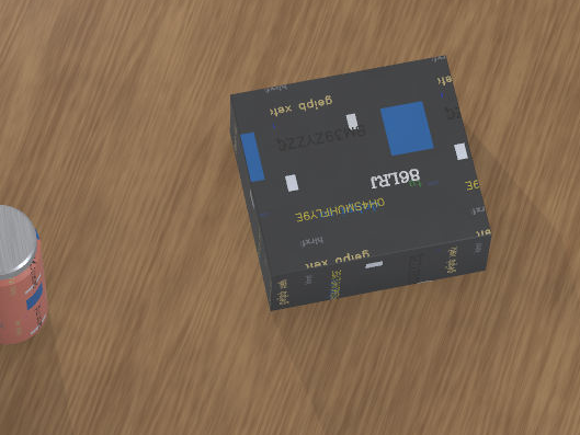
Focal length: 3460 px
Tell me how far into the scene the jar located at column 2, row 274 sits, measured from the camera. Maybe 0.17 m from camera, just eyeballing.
Roughly 2.84 m.
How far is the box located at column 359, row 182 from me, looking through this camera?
Roughly 2.96 m.
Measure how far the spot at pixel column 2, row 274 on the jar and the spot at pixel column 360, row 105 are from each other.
Roughly 0.36 m.
